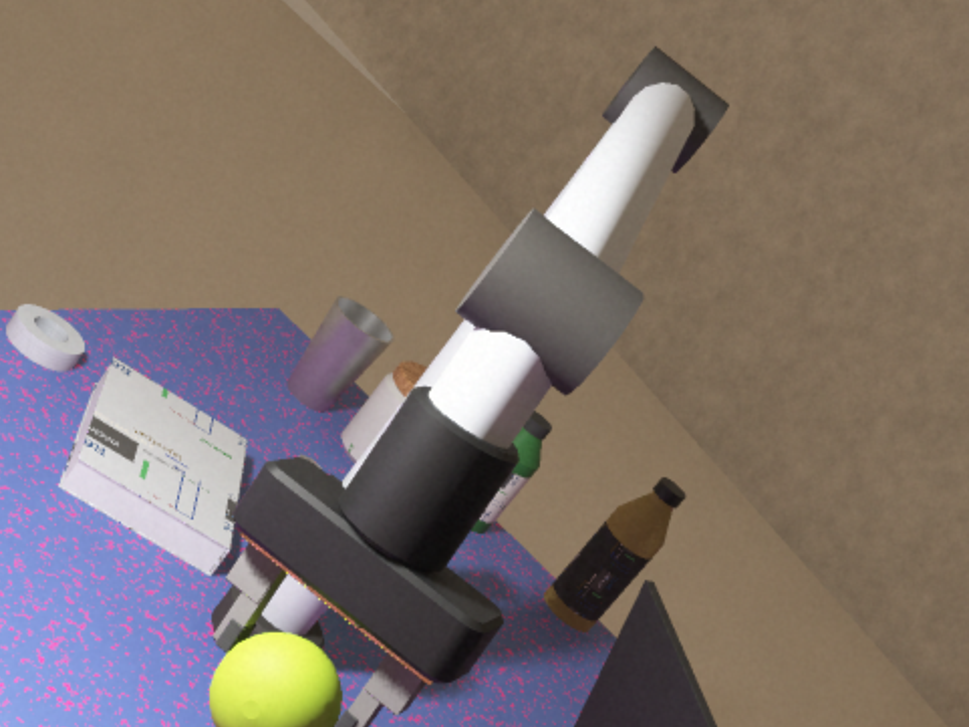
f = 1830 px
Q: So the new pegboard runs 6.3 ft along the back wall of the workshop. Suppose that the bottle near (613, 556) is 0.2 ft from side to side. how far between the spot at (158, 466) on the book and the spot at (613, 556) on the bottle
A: Roughly 1.9 ft
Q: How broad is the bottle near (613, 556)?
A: 0.2 ft
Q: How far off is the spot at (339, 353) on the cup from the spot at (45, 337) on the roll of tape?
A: Roughly 1.3 ft
